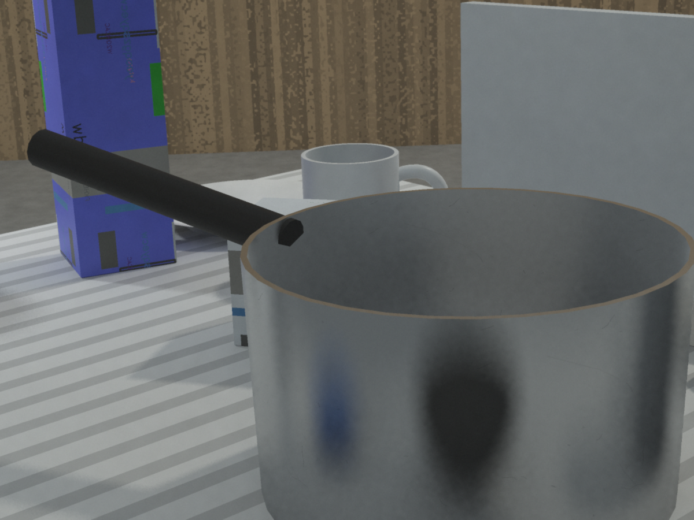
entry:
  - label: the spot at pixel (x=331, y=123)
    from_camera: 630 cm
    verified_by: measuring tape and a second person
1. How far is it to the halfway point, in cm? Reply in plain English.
That would be 315 cm.
